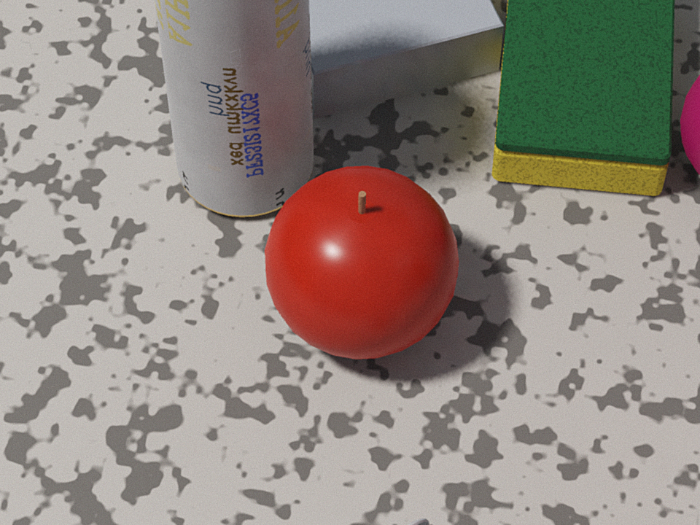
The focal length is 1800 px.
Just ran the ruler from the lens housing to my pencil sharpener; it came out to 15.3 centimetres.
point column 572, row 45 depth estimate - 70.1 centimetres
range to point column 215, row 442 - 63.5 centimetres
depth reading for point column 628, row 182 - 68.7 centimetres
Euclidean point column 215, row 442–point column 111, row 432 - 3.7 centimetres
